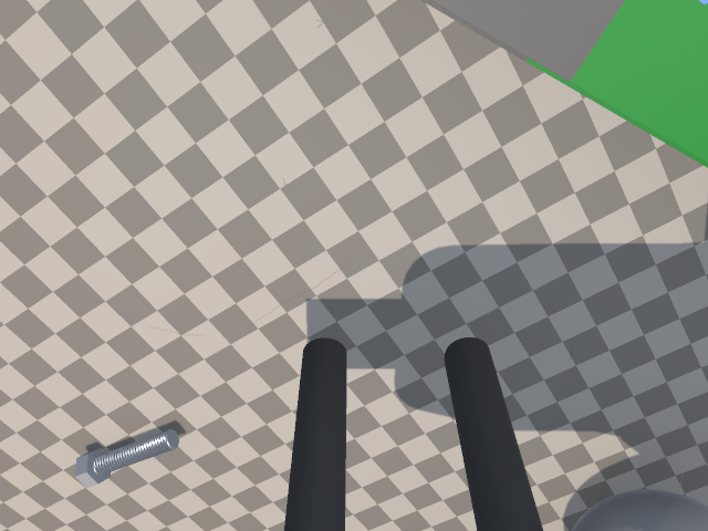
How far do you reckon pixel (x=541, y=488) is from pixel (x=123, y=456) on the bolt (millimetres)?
Close to 128 millimeters.
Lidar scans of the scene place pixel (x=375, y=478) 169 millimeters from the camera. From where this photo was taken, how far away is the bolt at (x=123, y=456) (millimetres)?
That's 156 millimeters.
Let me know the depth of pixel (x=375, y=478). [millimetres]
The depth is 169 millimeters.
